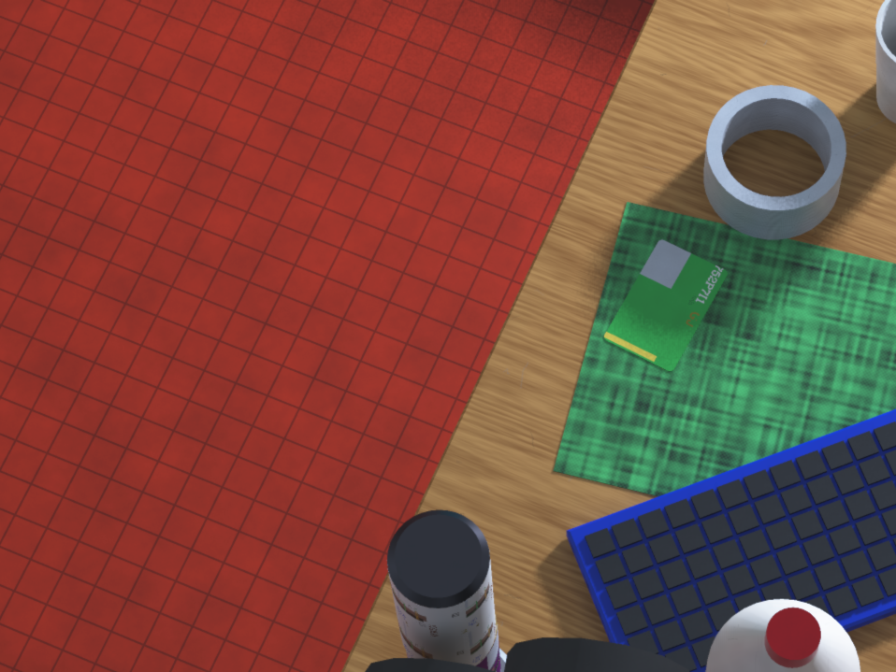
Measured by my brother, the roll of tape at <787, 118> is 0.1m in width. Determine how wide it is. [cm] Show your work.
Real size = 10.0 cm (from the question)
No estimate is needed, so the answer is 10.0 cm.
